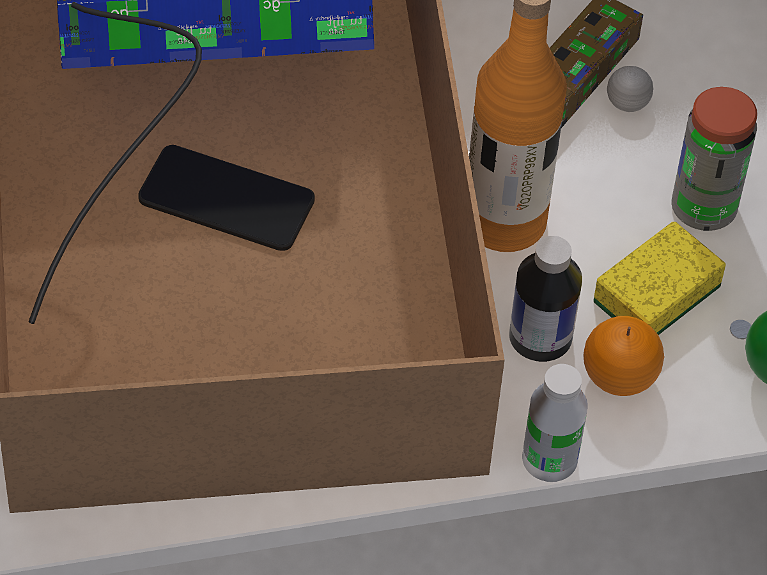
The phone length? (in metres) about 0.15 meters
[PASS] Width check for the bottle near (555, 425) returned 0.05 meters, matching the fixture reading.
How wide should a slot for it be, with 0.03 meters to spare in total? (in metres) 0.08 meters
